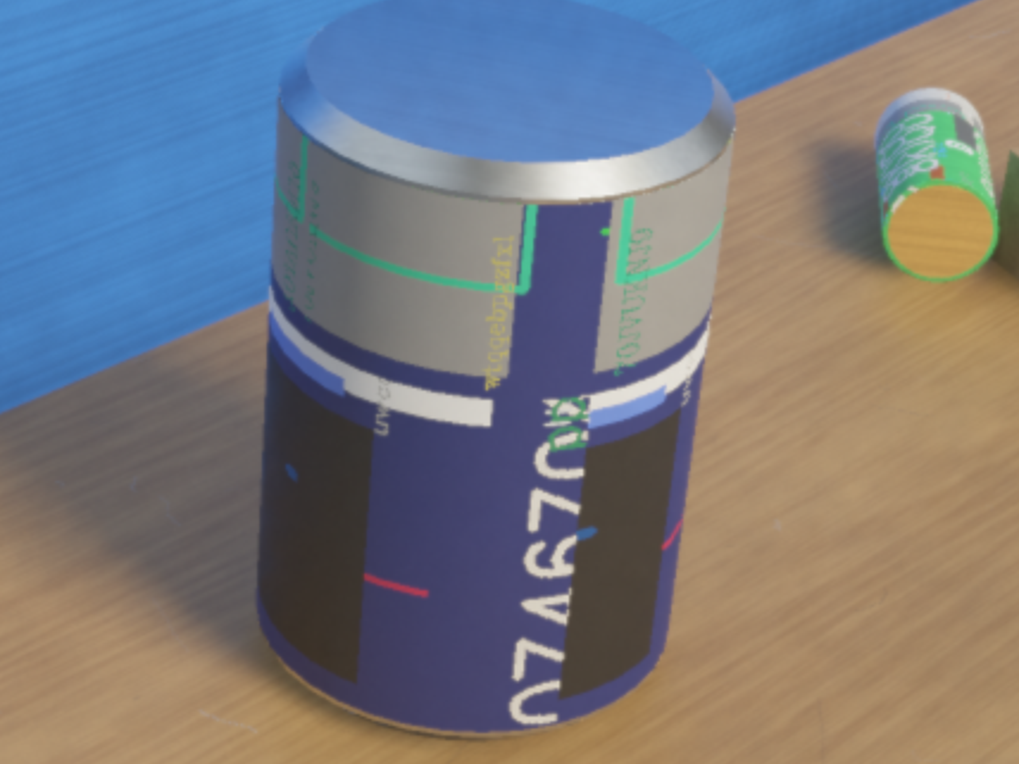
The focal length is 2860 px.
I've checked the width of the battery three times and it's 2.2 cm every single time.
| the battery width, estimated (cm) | 2.2 |
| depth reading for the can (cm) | 39.1 |
